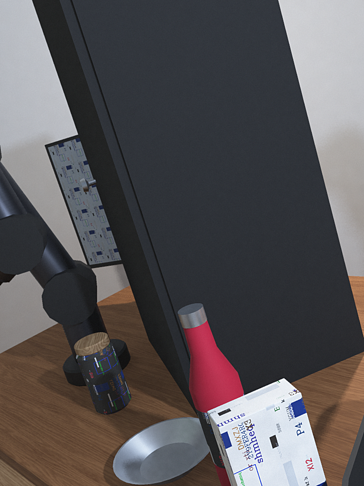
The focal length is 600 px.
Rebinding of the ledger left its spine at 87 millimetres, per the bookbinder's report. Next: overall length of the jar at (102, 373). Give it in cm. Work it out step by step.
Distance from the camera ~ 100.6 cm
Opposite edges: (88, 335), (117, 411)
Apparent size = sqrt((117 - 88)**2 + (411 - 335)**2) = 81 px
Real size = distance from the camera * apparent size / focal length = 100.6 * 81 / 600 = 13.6 cm
